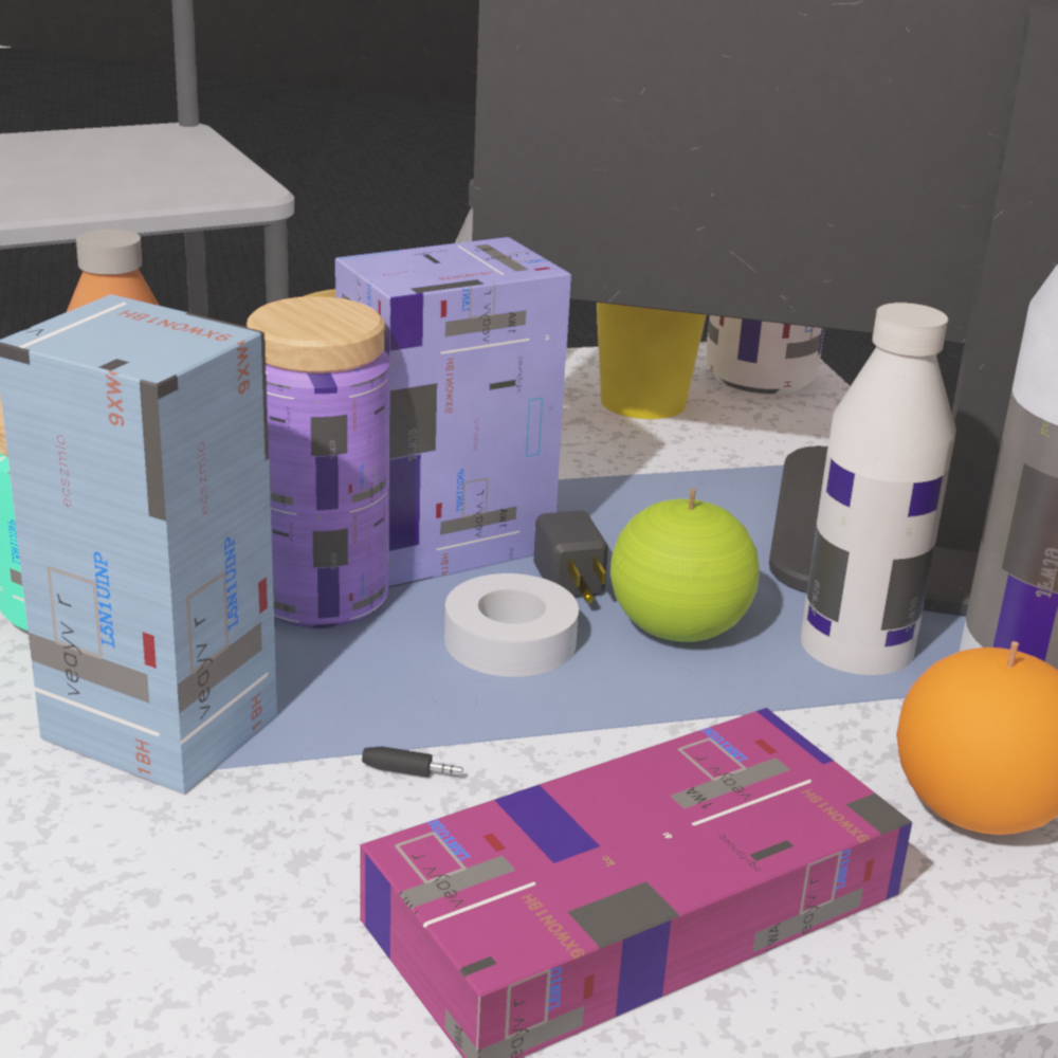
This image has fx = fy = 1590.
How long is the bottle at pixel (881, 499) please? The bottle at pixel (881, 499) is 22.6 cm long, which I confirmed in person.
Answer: 22.6 cm
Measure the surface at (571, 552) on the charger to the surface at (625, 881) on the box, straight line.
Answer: 33.2 cm
